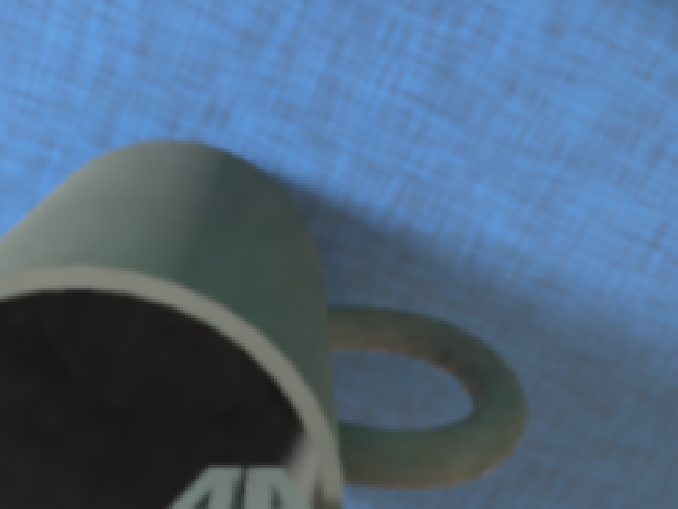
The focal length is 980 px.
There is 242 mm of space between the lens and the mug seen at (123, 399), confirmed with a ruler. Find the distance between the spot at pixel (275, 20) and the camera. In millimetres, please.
It's 223 mm away.

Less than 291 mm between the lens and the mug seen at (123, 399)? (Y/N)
Y

